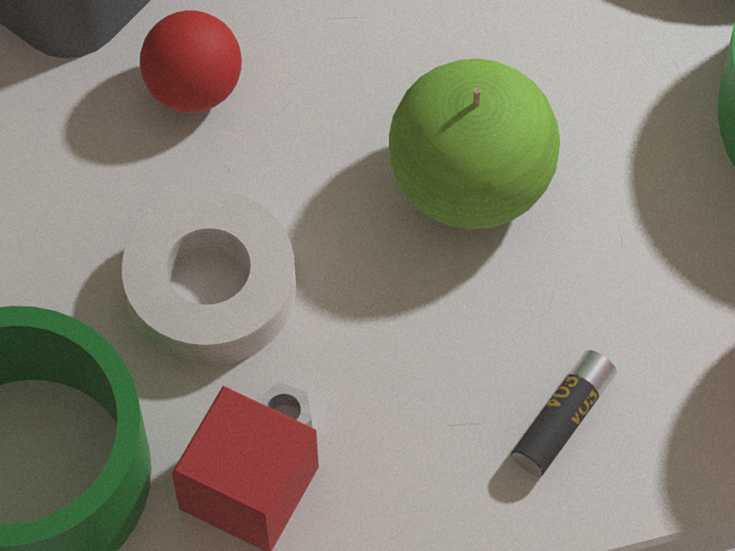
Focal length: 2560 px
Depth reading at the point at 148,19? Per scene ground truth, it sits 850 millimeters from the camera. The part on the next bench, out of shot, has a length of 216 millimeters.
850 millimeters

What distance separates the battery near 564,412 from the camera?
773 millimeters

